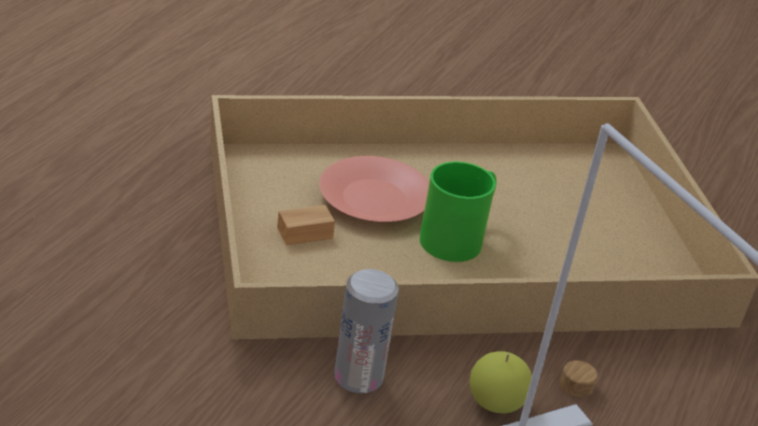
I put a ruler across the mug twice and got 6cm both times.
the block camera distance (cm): 113
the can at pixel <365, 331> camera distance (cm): 94
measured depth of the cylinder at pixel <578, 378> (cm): 99
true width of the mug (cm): 6
